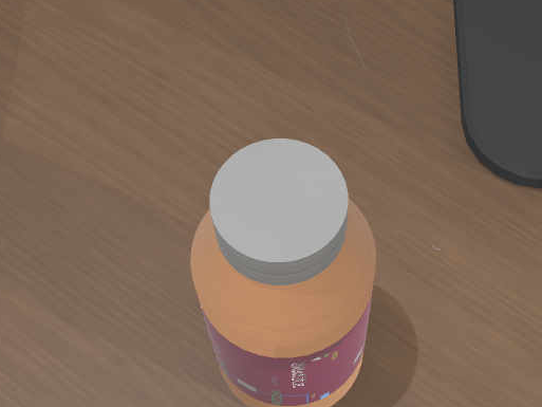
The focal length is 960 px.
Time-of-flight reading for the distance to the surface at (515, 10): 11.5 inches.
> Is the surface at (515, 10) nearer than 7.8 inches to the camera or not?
Nope
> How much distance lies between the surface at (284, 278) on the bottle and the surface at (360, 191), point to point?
4 inches
